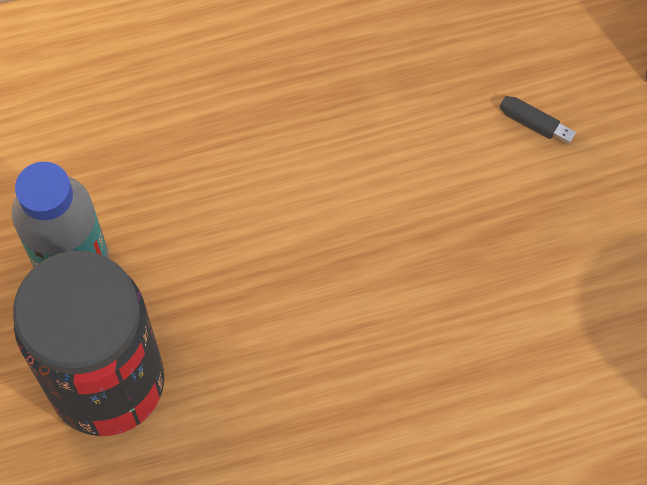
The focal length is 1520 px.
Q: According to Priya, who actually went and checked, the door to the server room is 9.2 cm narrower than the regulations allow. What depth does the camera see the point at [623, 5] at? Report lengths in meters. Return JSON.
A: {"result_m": 1.005}
